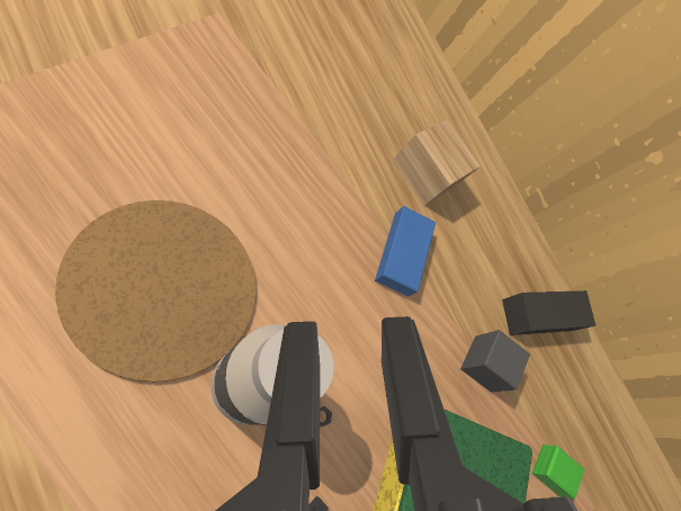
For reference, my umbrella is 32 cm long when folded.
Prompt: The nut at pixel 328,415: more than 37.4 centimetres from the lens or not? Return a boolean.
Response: false

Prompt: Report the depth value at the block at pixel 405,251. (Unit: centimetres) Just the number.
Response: 30.9

